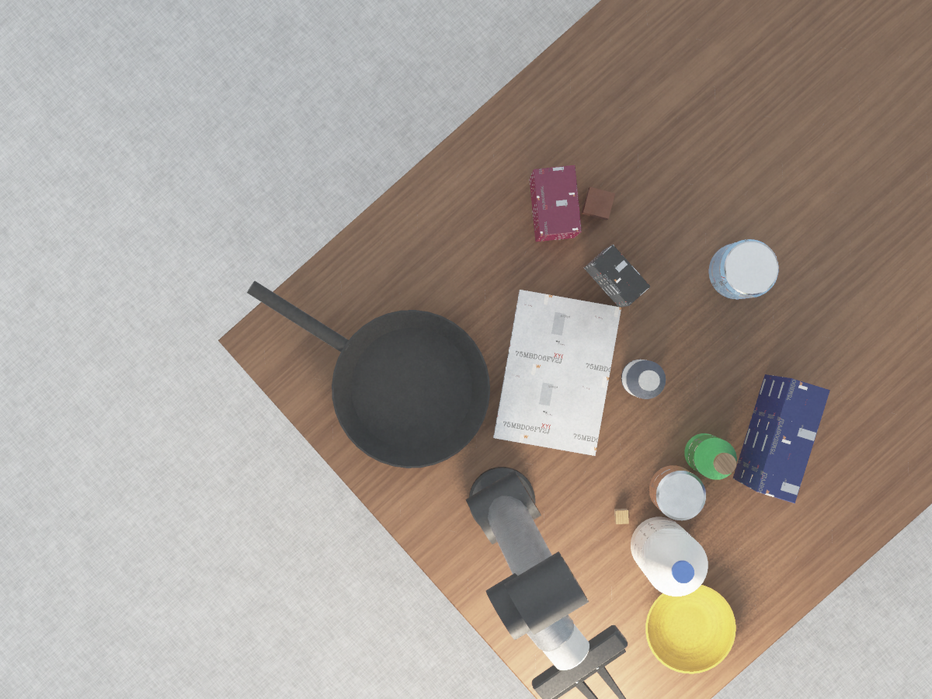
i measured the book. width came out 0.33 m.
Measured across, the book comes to 0.33 m.
